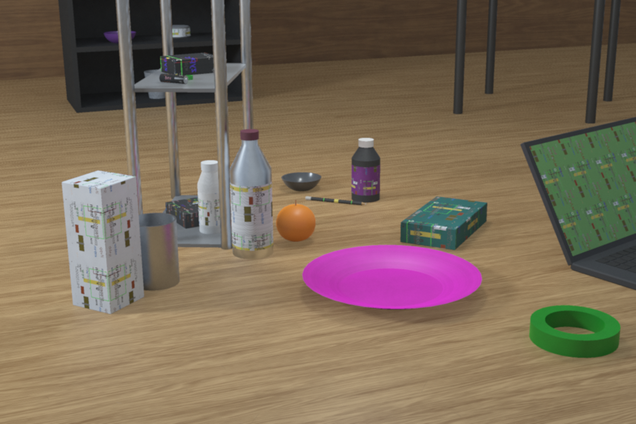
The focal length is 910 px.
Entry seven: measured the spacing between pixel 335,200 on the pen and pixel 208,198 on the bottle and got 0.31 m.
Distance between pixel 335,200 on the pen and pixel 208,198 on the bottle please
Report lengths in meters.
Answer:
0.31 m
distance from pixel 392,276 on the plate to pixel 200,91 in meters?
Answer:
approx. 0.427 m
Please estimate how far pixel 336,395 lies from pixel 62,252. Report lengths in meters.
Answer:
approx. 0.673 m
